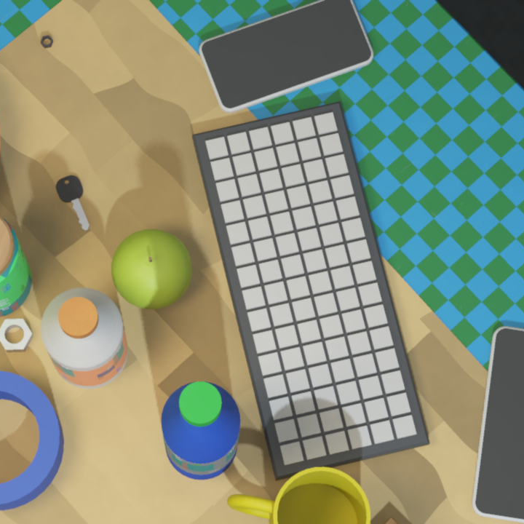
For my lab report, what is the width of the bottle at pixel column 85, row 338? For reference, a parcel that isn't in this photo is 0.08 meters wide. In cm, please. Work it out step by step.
Depth ≈ 148.3 cm
Opposite edges: (48, 353), (122, 323)
Size in the image = √((122 - 48)² + (353 - 323)²) = 80 px
Focal length ≈ 1910 px
True size = depth · size in the image / focal length = 148.3 · 80 / 1910 = 6.2 cm
